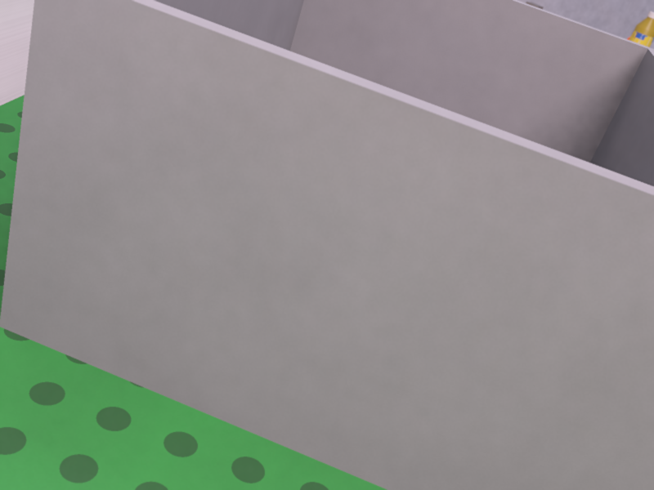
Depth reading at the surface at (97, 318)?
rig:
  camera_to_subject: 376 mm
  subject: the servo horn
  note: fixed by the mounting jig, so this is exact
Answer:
It's about 339 mm away.
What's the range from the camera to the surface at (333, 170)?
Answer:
281 mm.
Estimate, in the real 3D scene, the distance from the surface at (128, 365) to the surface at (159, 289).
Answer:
My estimate is 47 mm.
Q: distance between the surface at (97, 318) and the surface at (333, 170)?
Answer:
About 135 mm.
